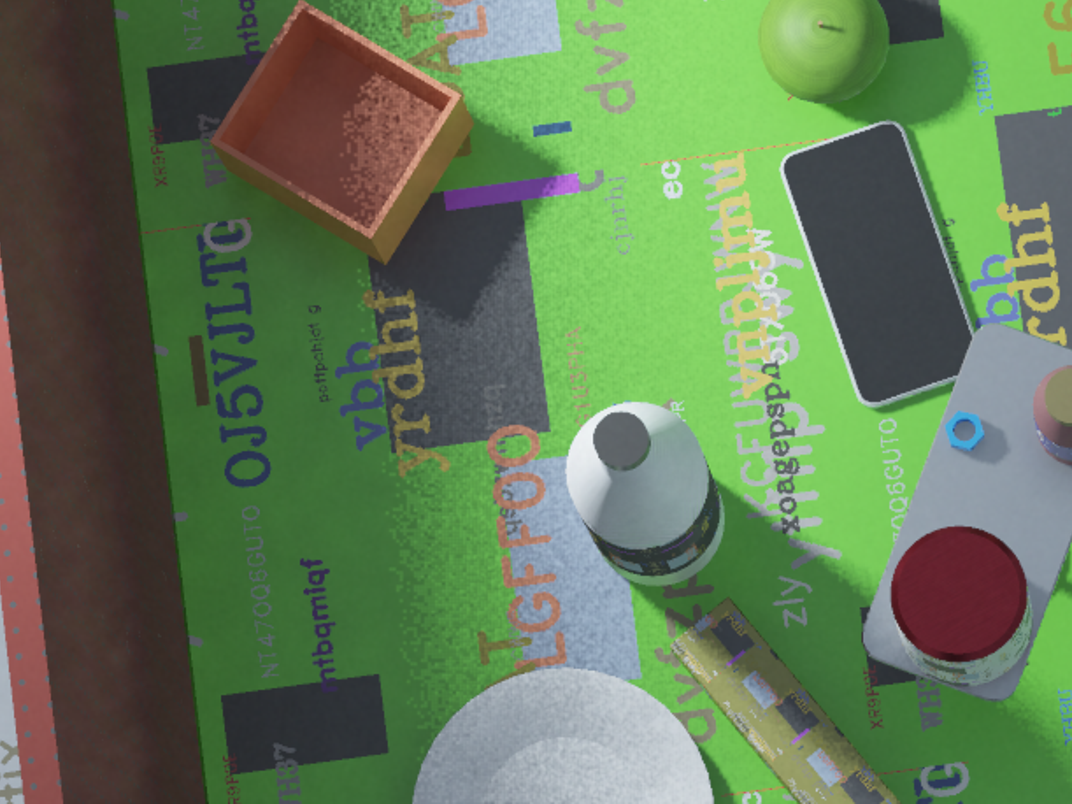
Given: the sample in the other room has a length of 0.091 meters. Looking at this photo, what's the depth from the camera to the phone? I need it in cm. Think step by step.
True size ≈ 15.4 cm
Edges: (838, 138), (924, 390)
Size in pixels = √((924 - 838)² + (390 - 138)²) = 266 px
Focal length ≈ 9350 px
Depth = focal length · true size / size in pixels = 9350 · 15.4 / 266 = 541.3 cm
